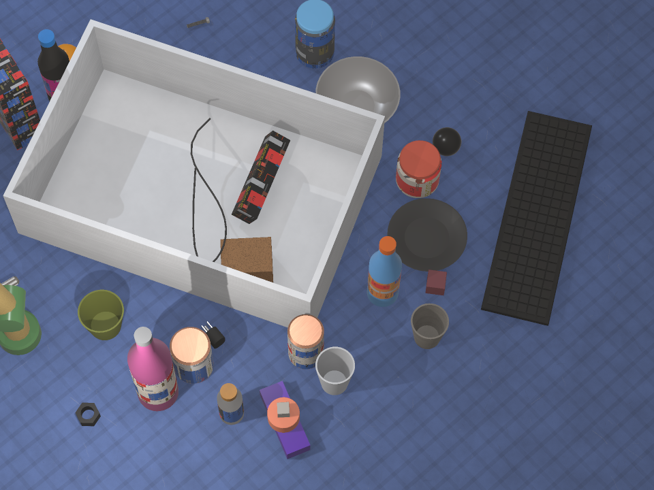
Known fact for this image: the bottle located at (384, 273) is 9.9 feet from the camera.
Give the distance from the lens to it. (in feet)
9.9 feet.
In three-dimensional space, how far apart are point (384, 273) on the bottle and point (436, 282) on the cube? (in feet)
0.5 feet.
